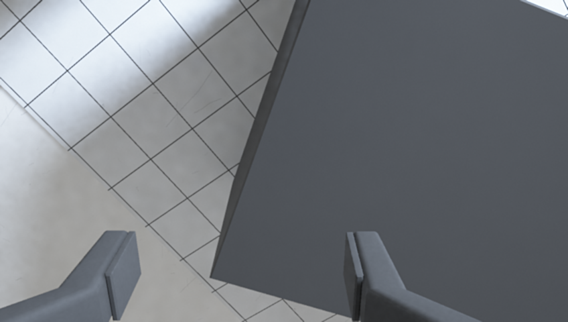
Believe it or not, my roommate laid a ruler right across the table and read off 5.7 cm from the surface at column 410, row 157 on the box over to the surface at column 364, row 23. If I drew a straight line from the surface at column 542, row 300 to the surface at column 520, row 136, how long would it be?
approximately 8.8 cm
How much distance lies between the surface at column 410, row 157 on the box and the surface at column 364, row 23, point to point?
5.7 cm
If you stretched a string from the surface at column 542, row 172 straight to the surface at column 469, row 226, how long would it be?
approximately 3.7 cm
